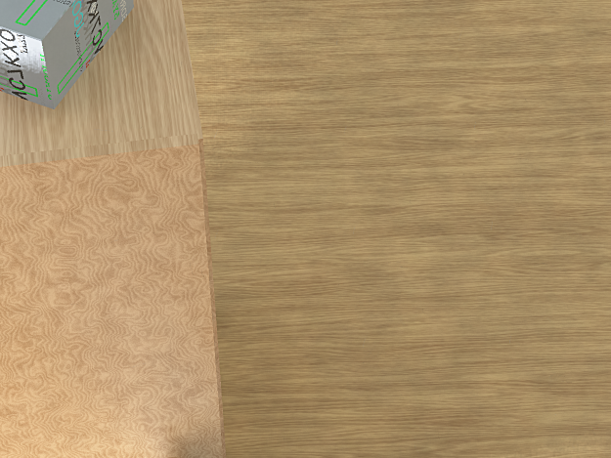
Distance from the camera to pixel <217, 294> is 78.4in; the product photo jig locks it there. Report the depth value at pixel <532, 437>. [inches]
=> 72.8in
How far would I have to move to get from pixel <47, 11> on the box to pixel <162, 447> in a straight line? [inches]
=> 23.6in
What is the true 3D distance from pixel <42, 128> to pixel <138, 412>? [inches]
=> 16.8in
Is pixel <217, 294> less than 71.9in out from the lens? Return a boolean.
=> False
